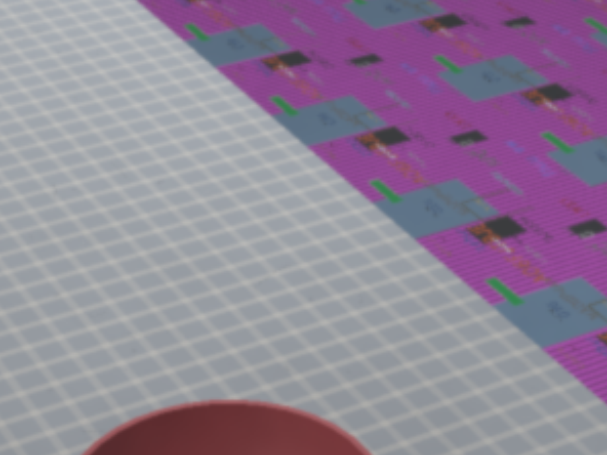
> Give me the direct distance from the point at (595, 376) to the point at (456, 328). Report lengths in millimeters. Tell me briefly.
Around 1310 millimeters.
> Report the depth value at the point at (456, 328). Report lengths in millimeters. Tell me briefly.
I'd say 949 millimeters.
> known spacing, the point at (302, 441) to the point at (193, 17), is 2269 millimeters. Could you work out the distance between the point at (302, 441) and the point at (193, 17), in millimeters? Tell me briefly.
You said it's 2269 millimeters.
